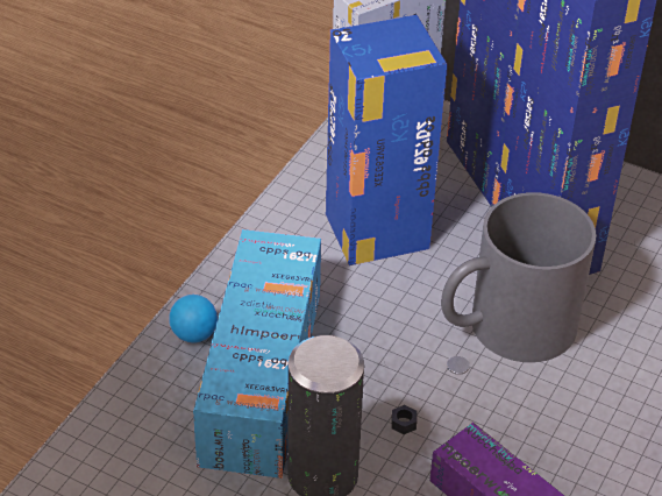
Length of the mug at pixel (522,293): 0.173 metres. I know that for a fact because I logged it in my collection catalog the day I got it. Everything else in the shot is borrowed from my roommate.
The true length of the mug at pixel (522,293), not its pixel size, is 0.173 metres.
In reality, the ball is 0.049 metres wide.
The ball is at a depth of 1.559 metres.
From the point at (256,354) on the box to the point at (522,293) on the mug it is 0.271 metres.
